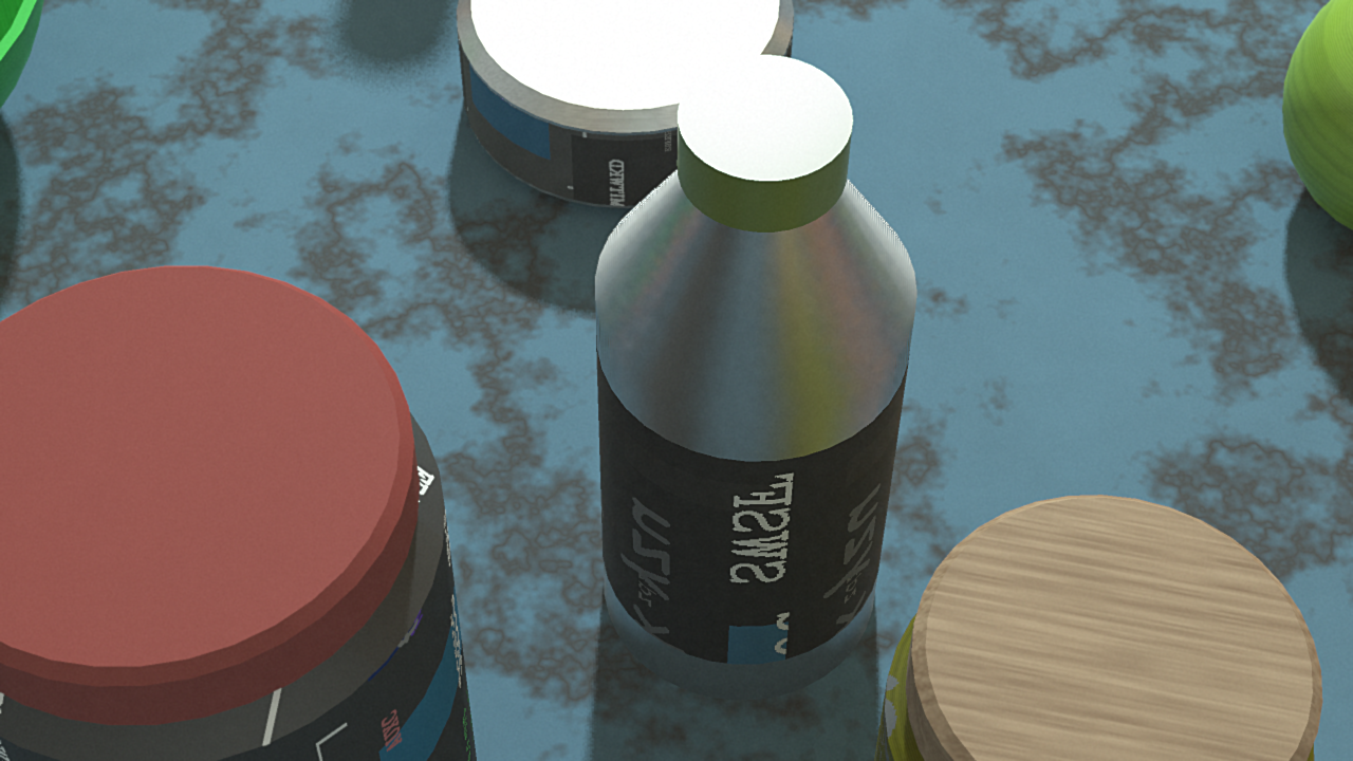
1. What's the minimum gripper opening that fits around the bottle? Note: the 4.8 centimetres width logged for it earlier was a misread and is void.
About 5.8 centimetres.
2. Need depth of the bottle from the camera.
That's 40.5 centimetres.
